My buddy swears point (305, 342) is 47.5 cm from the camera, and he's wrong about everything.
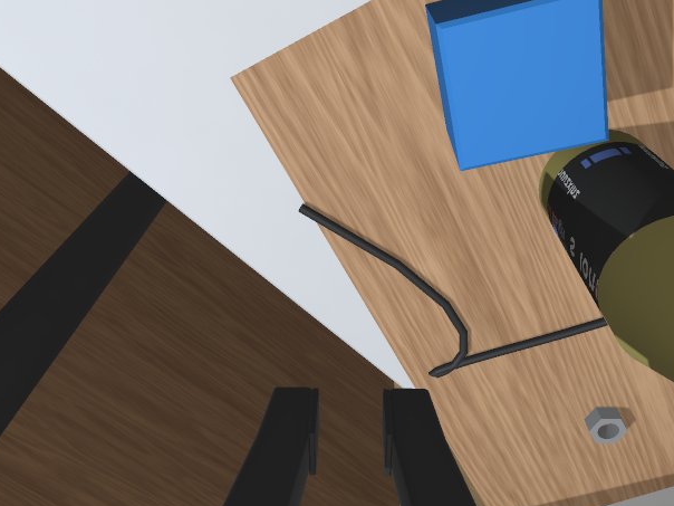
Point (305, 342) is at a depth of 91.2 cm.
